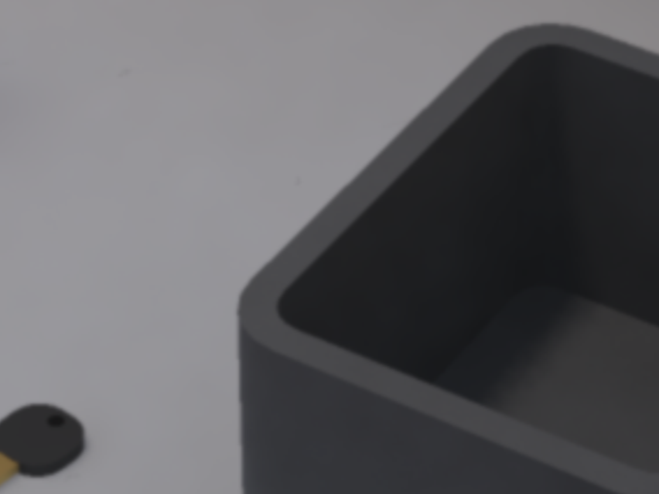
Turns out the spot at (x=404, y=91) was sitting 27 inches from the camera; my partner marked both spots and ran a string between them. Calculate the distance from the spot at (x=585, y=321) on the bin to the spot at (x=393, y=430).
4 inches
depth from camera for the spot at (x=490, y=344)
25 inches
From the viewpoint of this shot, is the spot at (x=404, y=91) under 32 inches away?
yes
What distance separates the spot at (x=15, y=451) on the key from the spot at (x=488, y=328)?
3 inches
